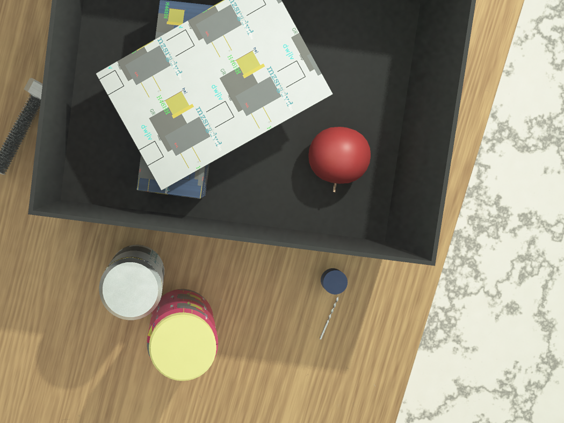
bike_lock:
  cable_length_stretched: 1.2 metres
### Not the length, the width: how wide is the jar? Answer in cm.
7.1 centimeters

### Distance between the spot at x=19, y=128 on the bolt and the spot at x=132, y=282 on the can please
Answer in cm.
23.5 centimeters

